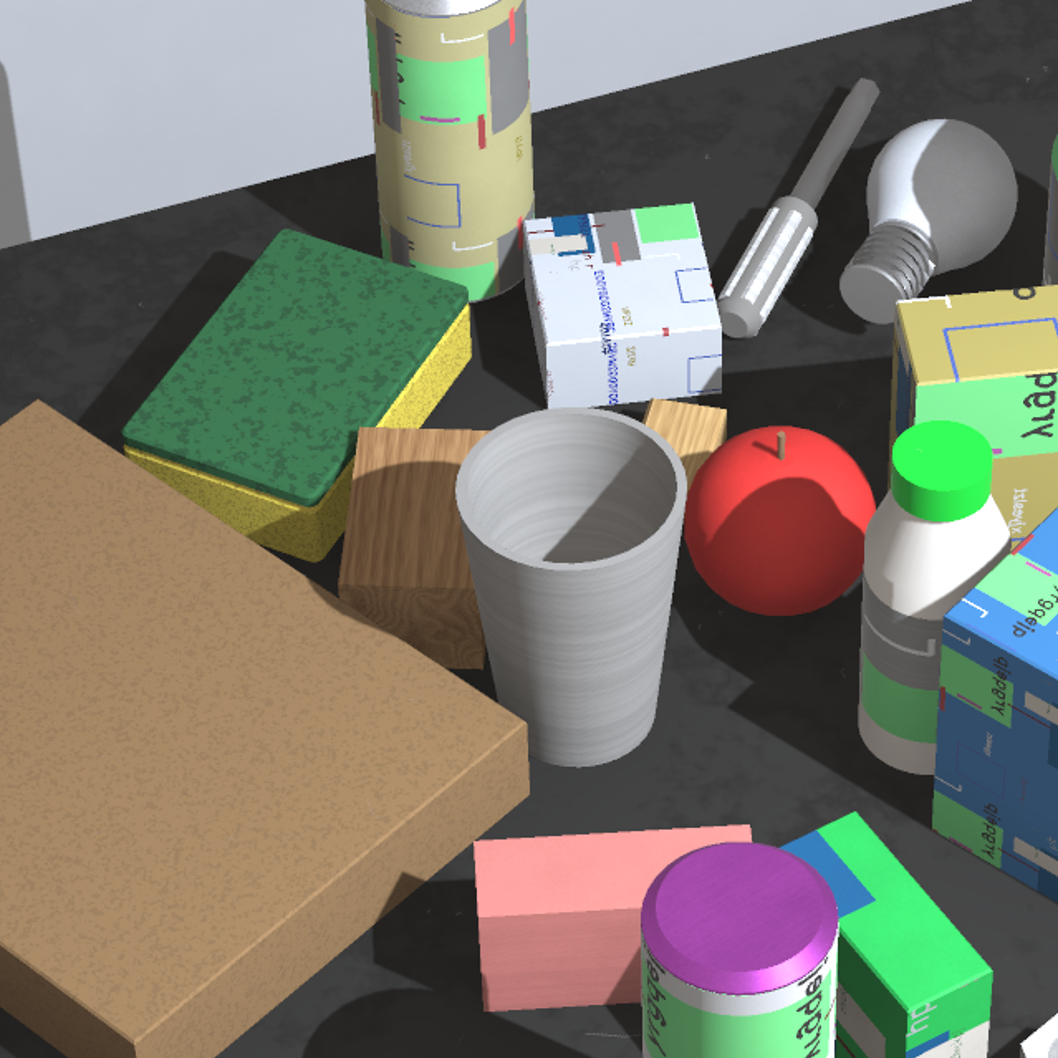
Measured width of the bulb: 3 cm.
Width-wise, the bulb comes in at 3 cm.
